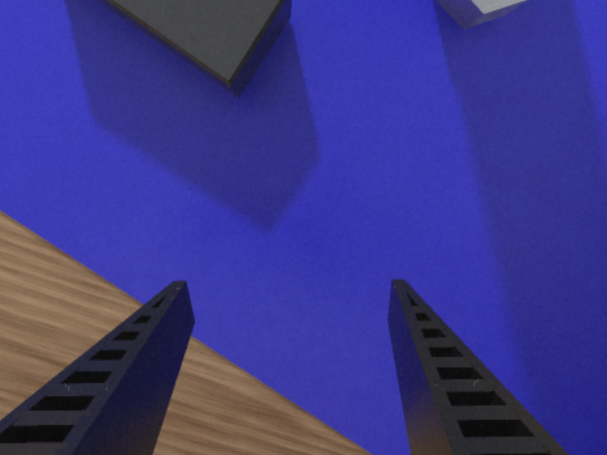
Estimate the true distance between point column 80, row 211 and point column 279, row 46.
10.3 cm.

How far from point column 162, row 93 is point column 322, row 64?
6.4 cm.

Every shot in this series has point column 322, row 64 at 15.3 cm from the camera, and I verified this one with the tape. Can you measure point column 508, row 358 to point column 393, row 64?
14.7 cm.

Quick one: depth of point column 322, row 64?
15.3 cm.

